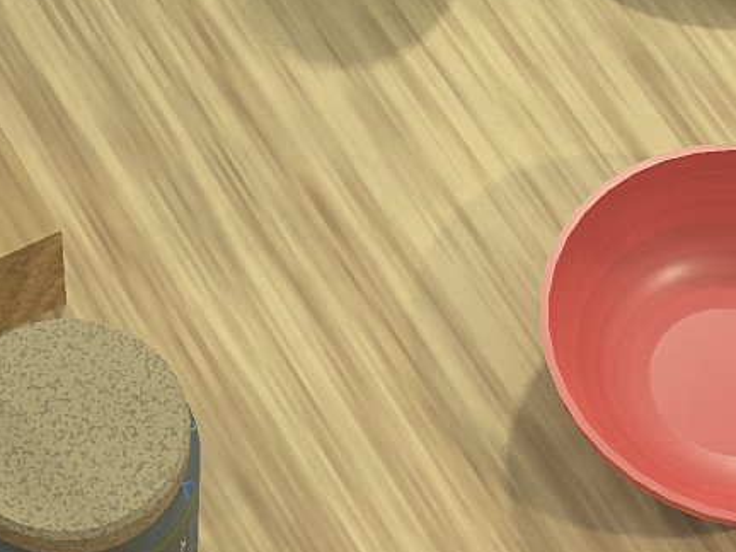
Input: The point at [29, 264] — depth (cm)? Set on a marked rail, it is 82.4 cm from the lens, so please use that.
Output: 82.4
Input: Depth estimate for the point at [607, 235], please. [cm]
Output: 85.8
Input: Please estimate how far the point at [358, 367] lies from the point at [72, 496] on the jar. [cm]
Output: 17.6
